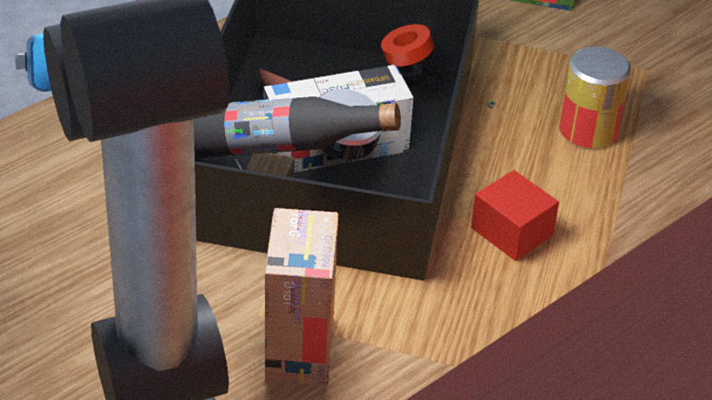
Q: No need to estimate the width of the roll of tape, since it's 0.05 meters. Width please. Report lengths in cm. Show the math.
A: Real size = 5.0 cm (your figure)
So the width is 5.0 cm.
